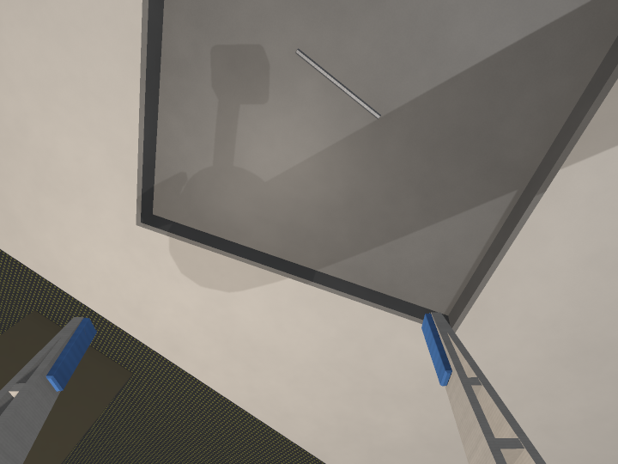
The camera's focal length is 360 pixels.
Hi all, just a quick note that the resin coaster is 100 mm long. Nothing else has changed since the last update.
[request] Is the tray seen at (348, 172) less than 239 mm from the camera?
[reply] No.
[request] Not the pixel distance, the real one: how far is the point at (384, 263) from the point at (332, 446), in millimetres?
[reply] 280 mm.
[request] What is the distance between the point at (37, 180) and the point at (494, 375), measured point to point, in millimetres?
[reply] 495 mm.
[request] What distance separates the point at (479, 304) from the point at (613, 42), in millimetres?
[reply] 211 mm.
